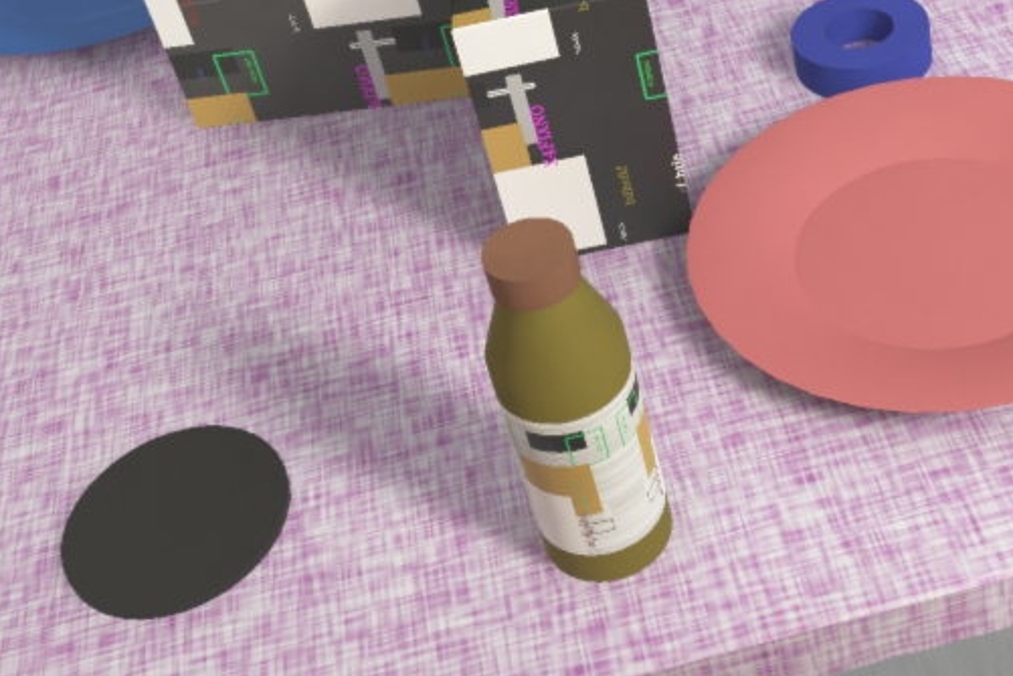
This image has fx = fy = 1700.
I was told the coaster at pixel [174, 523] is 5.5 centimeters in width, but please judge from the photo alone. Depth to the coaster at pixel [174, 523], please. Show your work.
Physical size ≈ 9.0 cm
Edge pixels: (74, 590), (277, 454)
Apparent size = √((277 − 74)² + (590 − 454)²) = 244 px
Depth = focal length × physical size / apparent size = 1700 × 9.0 / 244 = 62.7 cm
